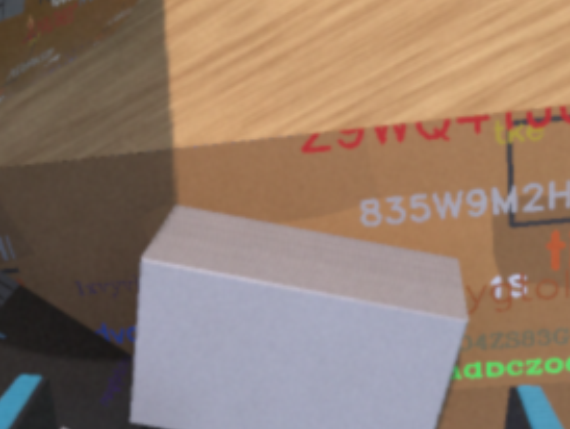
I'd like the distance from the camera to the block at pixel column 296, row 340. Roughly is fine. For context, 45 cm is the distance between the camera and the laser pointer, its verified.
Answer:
Estimated at 21 cm.
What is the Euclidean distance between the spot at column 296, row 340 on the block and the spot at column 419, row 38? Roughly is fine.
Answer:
~9 cm
